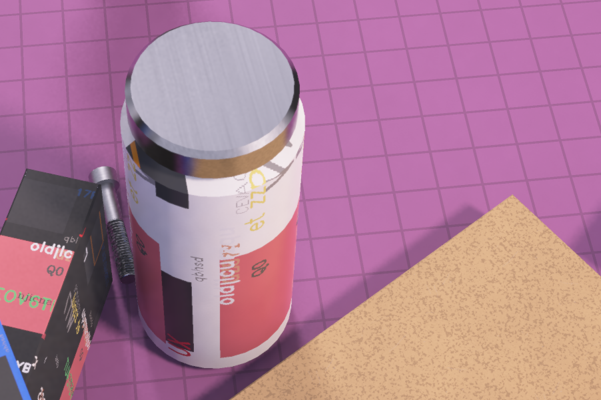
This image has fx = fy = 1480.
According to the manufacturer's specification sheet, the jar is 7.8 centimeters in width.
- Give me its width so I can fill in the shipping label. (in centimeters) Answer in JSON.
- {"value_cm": 7.8}
